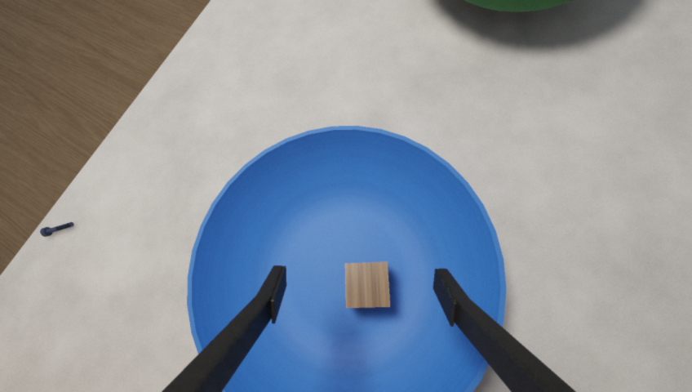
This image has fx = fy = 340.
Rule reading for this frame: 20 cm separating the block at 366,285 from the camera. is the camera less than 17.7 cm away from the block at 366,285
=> No
